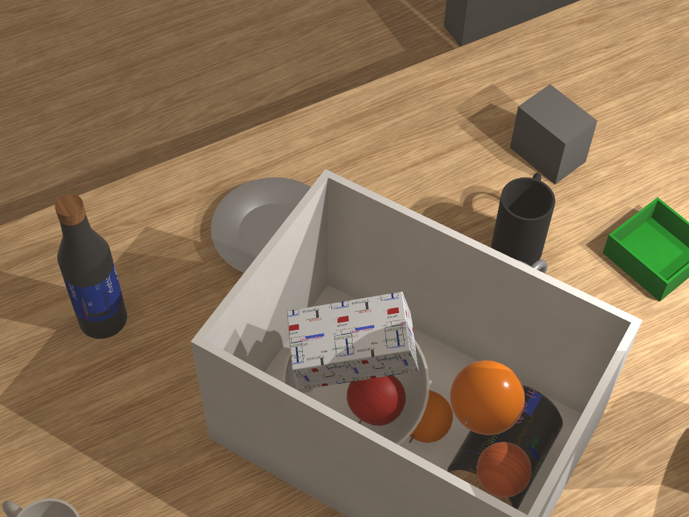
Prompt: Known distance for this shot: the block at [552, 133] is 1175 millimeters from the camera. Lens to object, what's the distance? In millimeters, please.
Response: 1175 millimeters

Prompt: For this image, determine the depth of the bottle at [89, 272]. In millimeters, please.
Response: 1022 millimeters

